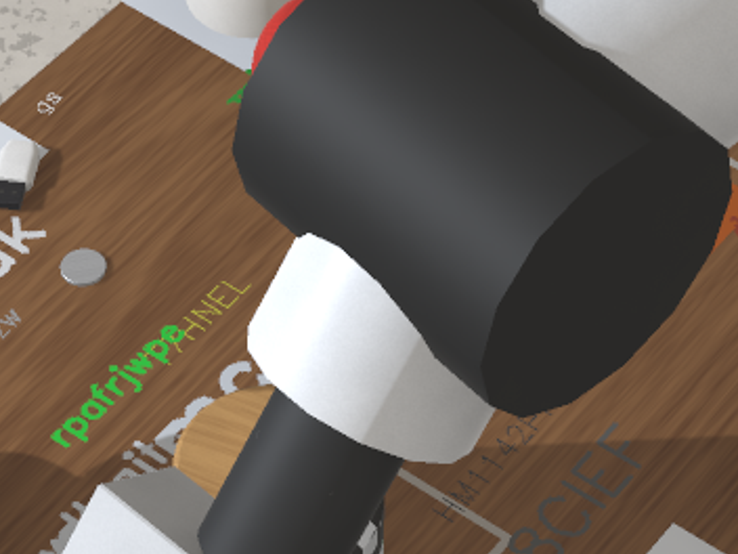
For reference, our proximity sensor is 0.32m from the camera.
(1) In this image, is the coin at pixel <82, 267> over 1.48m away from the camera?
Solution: no
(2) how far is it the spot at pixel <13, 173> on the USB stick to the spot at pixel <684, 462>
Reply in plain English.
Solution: That's roughly 0.31m.
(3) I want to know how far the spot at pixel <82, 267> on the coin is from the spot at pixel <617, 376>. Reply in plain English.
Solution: Approximately 0.22m.
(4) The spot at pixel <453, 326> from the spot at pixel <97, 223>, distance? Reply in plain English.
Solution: About 0.52m apart.
